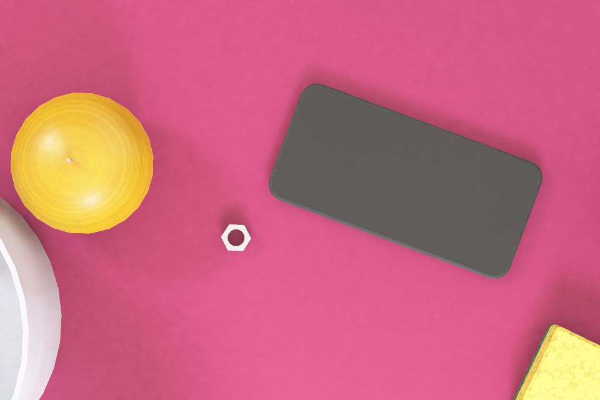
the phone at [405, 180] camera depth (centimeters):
83.9
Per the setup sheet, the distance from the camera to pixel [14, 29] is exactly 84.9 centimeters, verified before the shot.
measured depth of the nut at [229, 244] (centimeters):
83.9
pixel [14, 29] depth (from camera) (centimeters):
84.9
